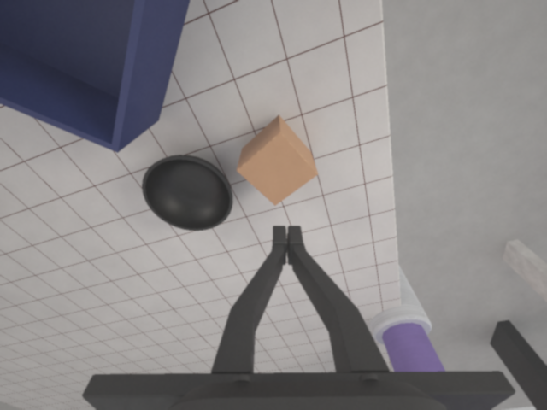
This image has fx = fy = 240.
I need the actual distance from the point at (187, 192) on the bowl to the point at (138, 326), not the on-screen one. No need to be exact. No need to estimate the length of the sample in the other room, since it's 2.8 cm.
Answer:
~30 cm
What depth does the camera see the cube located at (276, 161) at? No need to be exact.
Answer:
~19 cm
